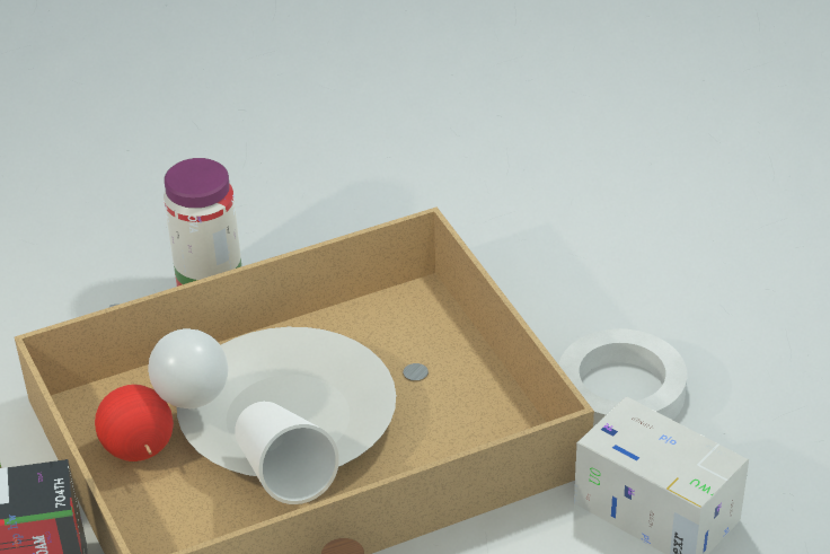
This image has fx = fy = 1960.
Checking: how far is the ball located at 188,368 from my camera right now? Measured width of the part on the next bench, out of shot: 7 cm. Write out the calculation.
Physical size ~ 6.5 cm
Edge pixels: (149, 368), (228, 368)
Size in the image = 228 - 149 = 79 px
Depth = focal length * physical size / size in the image = 1960 * 6.5 / 79 = 161.3 cm
